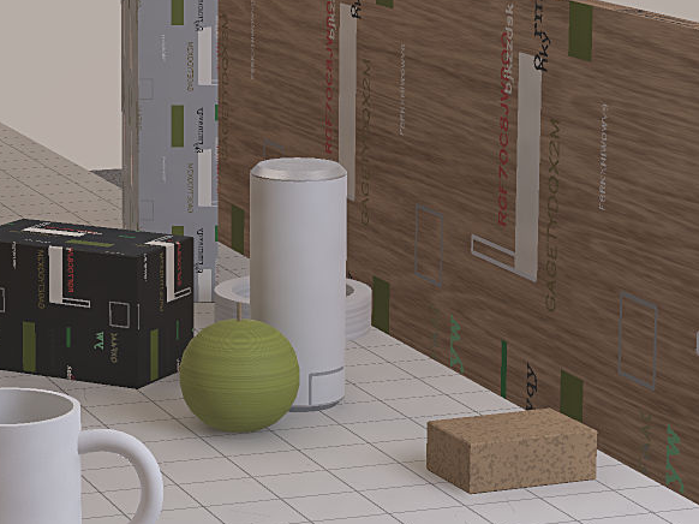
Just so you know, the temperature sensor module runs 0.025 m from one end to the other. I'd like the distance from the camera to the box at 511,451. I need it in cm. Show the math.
True span ≈ 8.5 cm
Endpoints: (427, 460), (596, 441)
Span in pixels = √((596 − 427)² + (460 − 441)²) = 170 px
Focal length ≈ 2770 px
Distance = focal length × true span / span in pixels = 2770 × 8.5 / 170 = 138.5 cm
